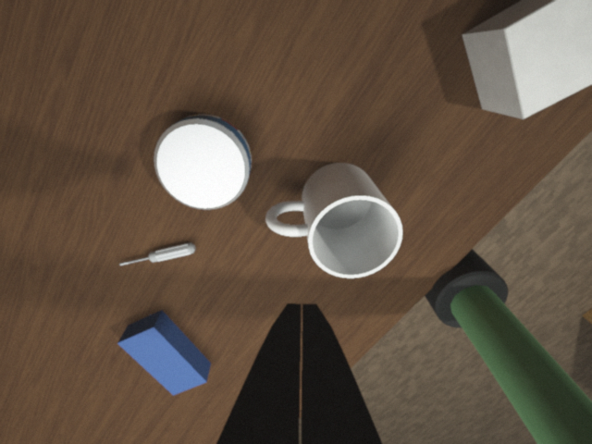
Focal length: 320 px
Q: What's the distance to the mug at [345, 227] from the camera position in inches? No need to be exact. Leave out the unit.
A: 14
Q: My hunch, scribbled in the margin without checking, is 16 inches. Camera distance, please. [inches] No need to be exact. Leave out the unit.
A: 14
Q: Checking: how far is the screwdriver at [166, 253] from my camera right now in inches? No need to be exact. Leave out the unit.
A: 14
